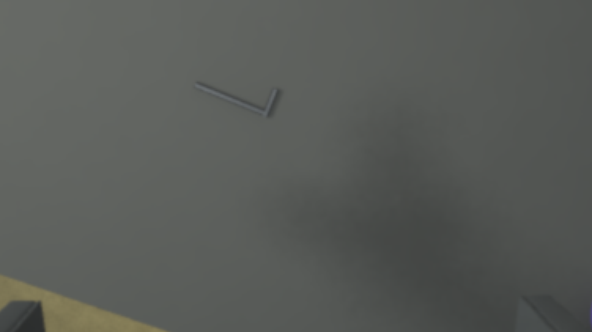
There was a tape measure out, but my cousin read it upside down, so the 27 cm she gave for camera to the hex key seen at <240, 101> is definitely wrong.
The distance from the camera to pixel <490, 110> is 38 cm.
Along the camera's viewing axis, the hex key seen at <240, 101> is 37.3 cm out.
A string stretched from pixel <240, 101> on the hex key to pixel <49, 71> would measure 14.8 cm.
